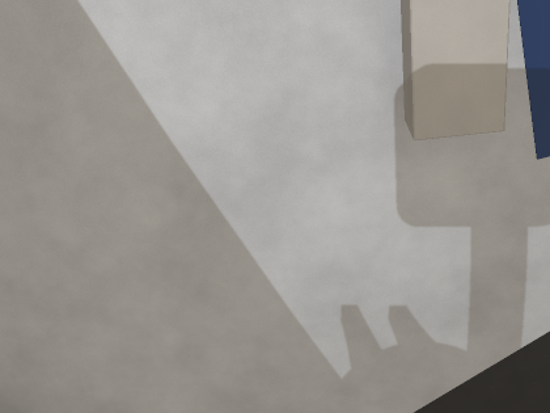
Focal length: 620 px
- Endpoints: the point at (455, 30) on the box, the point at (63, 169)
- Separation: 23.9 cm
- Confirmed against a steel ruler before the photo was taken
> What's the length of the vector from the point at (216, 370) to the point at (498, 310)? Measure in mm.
Straight line: 203 mm.
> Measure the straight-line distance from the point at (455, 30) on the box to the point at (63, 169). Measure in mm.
239 mm, as you mentioned.
